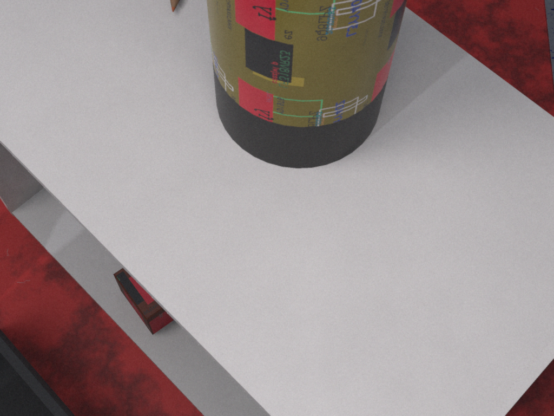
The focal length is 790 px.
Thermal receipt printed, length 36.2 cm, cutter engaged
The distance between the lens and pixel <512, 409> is 58.5 cm.
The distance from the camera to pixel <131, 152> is 40.6 cm.
